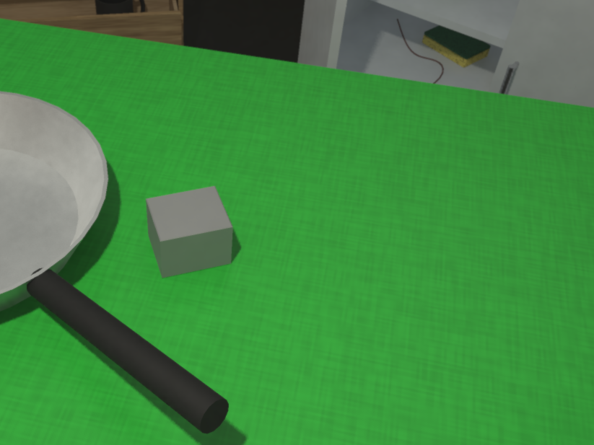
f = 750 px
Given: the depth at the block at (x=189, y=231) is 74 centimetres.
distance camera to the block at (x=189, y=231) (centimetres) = 74
